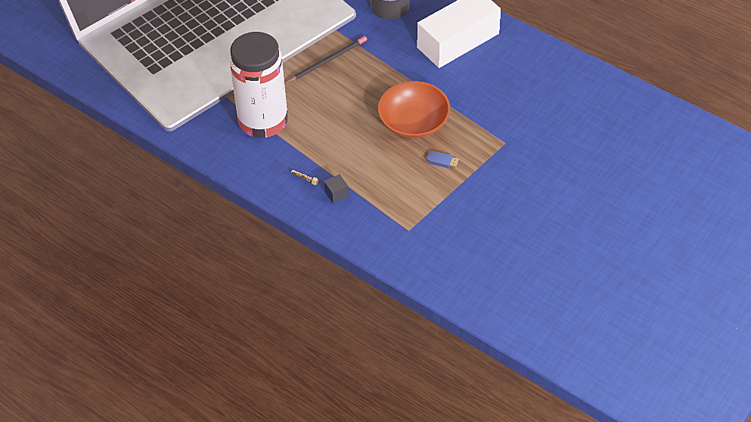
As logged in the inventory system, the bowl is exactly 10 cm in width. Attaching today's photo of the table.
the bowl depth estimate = 198 cm.
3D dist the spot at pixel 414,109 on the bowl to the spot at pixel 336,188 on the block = 19 cm.
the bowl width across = 10 cm.
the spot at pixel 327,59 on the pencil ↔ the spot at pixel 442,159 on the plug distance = 25 cm.
